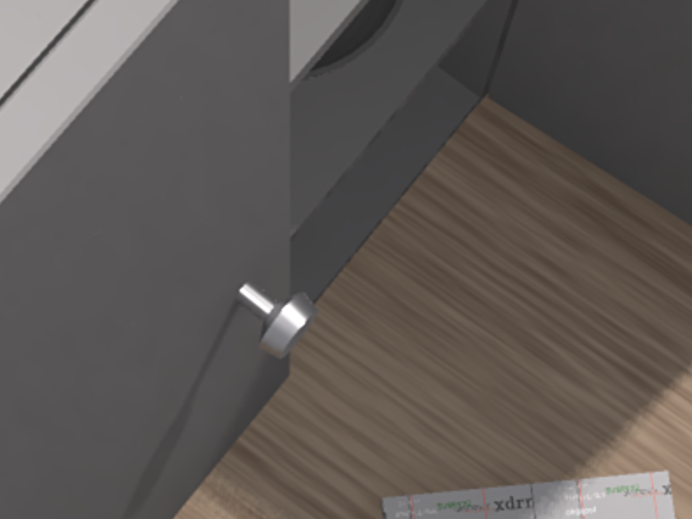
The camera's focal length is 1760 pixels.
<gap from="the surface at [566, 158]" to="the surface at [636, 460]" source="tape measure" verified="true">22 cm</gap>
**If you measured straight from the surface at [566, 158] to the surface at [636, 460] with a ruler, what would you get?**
22 cm

